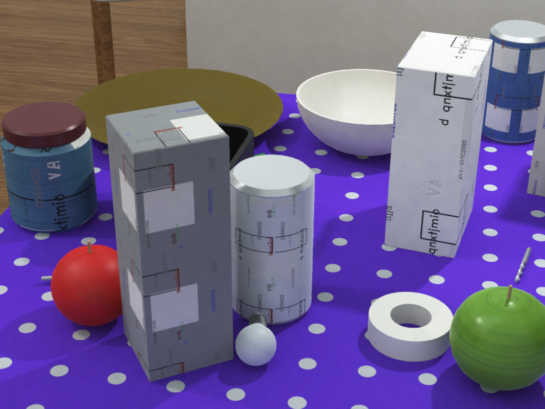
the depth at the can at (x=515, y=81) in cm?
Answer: approximately 101.9 cm
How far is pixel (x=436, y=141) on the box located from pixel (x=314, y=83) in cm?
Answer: approximately 29.7 cm
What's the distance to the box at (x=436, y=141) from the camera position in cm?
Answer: approximately 80.7 cm
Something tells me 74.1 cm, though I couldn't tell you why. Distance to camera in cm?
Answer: approximately 80.7 cm
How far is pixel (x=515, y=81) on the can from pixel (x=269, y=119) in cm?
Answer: approximately 26.7 cm
